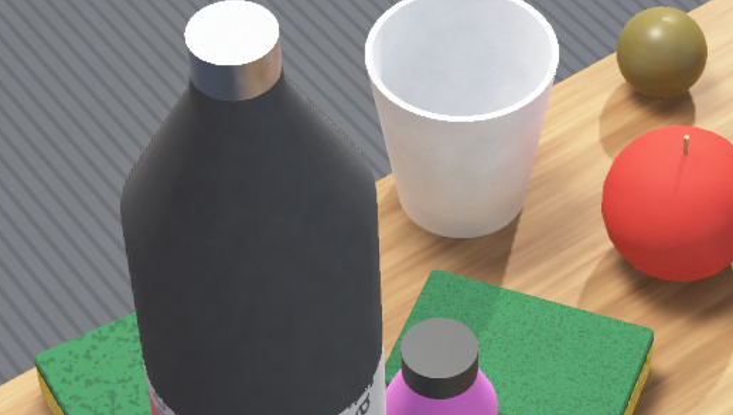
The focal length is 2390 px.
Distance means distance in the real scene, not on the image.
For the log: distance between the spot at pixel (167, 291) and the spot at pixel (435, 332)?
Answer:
About 158 mm, straight-line.
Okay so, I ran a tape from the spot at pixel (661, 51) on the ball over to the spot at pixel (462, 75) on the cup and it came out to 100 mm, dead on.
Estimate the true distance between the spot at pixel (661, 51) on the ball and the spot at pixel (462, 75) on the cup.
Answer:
100 mm
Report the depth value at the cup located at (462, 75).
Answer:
That's 1148 mm.
